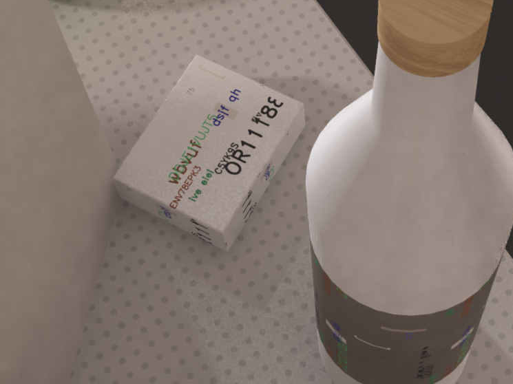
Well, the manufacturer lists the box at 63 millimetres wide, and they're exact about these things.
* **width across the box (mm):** 63
